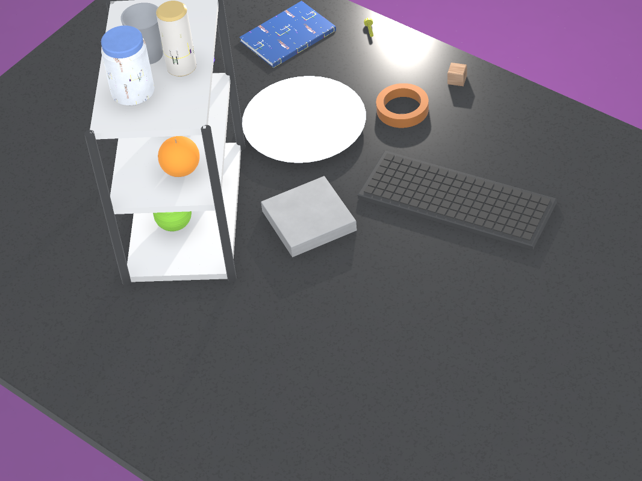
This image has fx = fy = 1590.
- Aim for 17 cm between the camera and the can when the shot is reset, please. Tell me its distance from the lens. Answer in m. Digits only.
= 2.72
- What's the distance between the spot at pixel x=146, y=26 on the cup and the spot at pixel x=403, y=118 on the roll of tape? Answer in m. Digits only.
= 0.63
